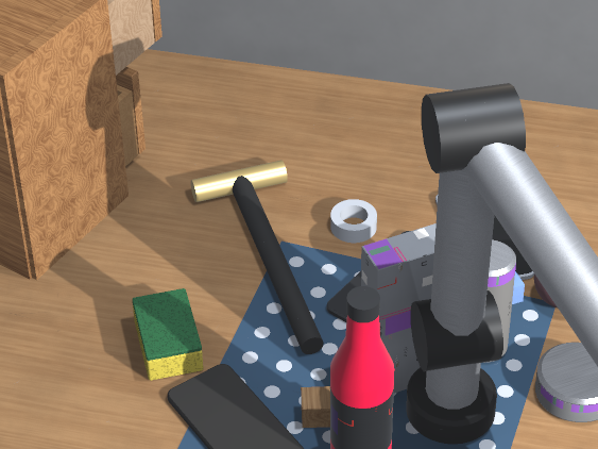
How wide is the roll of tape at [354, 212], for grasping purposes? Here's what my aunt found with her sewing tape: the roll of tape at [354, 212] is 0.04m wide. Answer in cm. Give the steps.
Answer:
Actual size = 4.0 cm, as given
There's nothing to calculate: the width is 4.0 cm.
